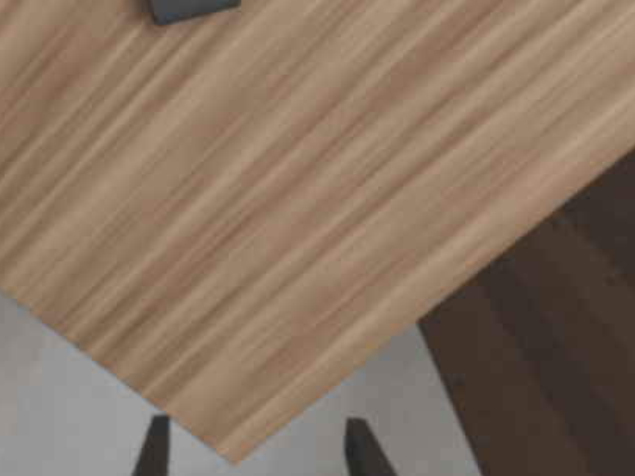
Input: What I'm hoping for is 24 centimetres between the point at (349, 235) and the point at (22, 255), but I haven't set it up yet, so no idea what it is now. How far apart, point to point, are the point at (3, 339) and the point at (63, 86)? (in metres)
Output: around 0.631 m
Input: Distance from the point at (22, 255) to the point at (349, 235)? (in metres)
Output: around 0.145 m
